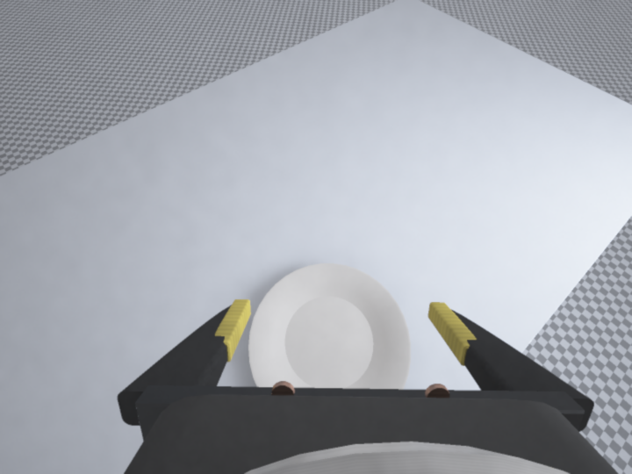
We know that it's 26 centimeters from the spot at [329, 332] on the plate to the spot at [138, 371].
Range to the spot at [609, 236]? 45.7 centimeters from the camera.
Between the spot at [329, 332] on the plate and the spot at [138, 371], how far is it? Using the given value, 26 centimeters.
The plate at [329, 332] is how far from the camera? That's 38 centimeters.
